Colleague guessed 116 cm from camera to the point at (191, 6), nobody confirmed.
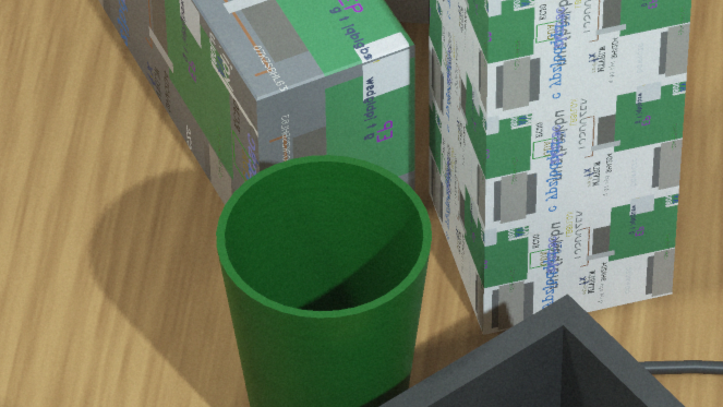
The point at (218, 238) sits 149 cm from the camera.
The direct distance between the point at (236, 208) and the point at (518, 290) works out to 14 cm.
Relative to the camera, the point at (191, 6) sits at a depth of 160 cm.
